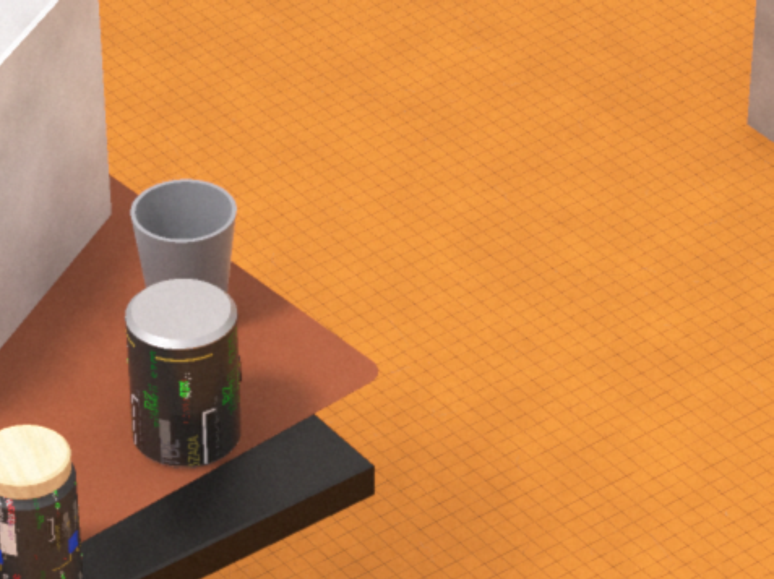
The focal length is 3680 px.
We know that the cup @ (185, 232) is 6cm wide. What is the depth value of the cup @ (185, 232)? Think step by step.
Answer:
Actual size = 6.0 cm (your figure)
Edge pixels: (135, 232), (233, 237)
Size in pixels = √((233 − 135)² + (237 − 232)²) = 98 px
Distance = focal length × actual size / size in pixels = 3680 × 6.0 / 98 = 225.3 cm
